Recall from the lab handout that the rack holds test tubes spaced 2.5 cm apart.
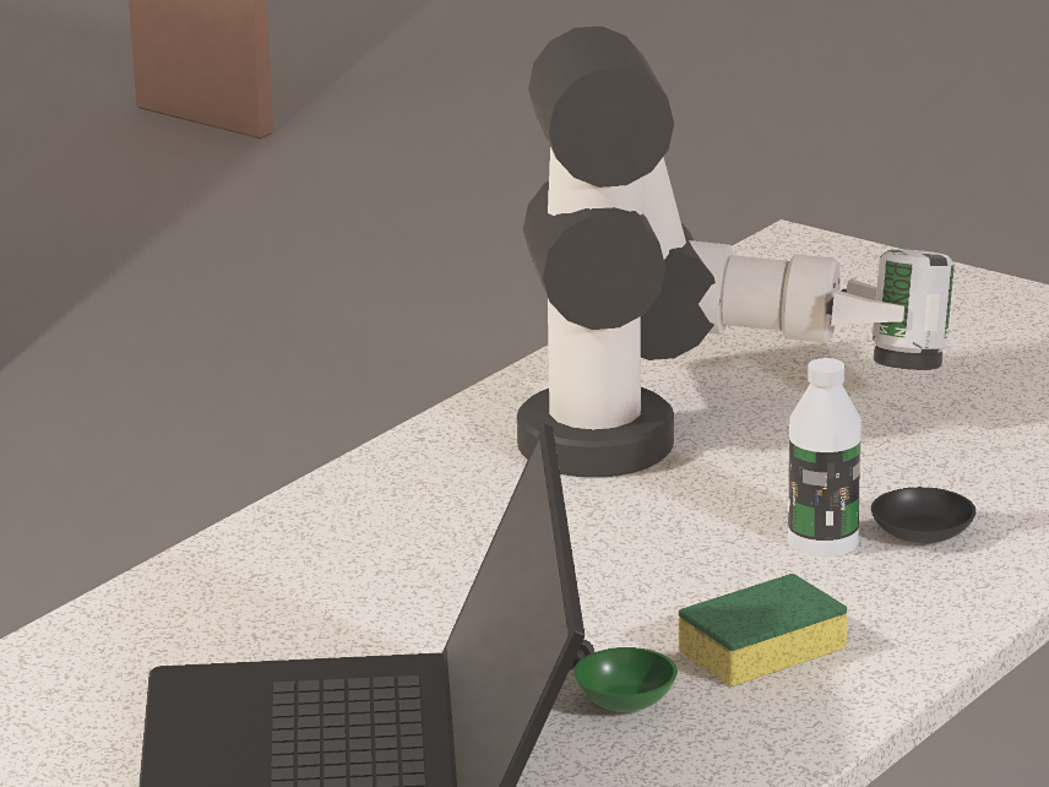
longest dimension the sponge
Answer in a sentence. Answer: The longest visible dimension of the sponge is 13 cm.
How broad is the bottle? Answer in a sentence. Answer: The span of the bottle from edge to edge is 6 cm.
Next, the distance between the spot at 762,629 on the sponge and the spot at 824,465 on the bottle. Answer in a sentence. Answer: As the crow flies, the spot at 762,629 on the sponge to the spot at 824,465 on the bottle is 21 cm.
